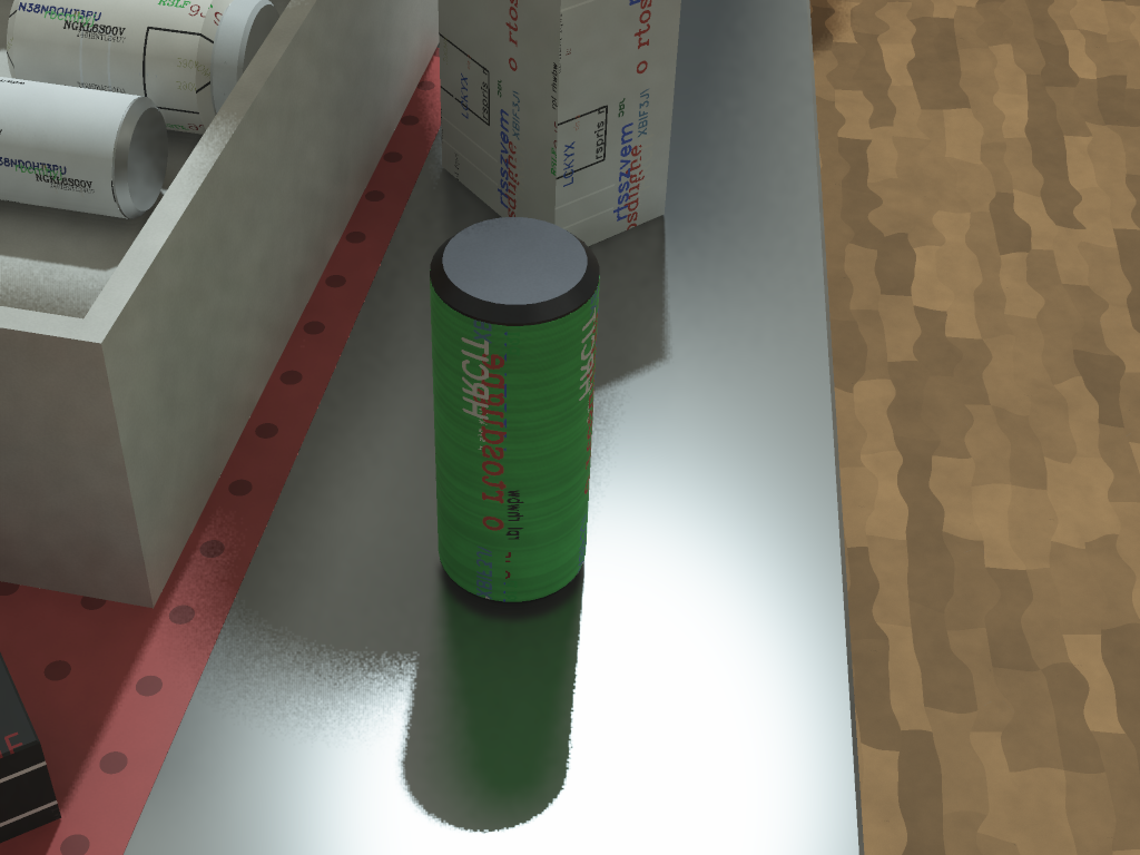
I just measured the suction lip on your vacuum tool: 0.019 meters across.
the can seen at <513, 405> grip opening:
0.05 meters
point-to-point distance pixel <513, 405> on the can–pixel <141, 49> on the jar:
0.33 meters
